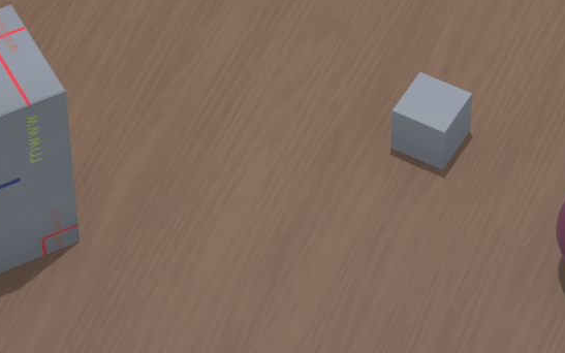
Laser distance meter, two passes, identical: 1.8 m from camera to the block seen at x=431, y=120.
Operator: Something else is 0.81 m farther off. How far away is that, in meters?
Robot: 2.61 m.
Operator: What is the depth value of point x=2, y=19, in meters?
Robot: 1.72 m.
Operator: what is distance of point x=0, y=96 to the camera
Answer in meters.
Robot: 1.68 m.
